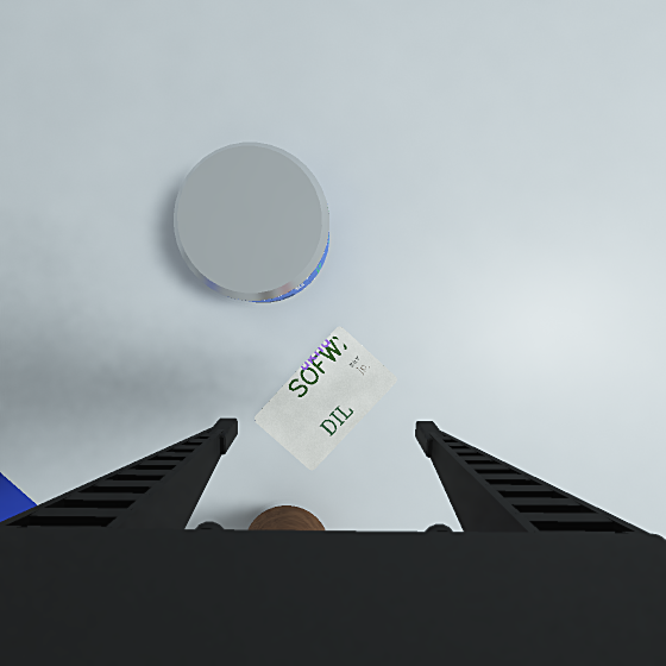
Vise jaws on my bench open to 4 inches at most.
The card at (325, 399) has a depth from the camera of 8 inches.
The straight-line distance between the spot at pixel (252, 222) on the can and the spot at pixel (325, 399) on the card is 5 inches.
